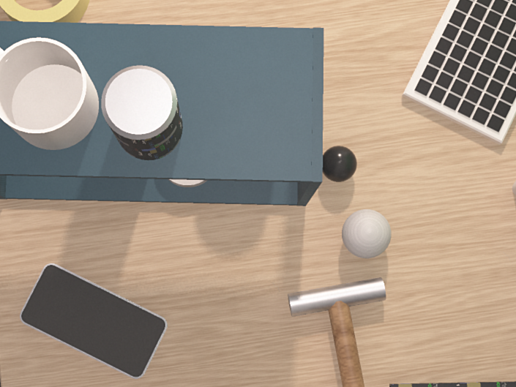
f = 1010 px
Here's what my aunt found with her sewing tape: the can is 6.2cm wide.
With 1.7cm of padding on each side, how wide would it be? 9.6cm
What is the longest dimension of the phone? 15.9cm
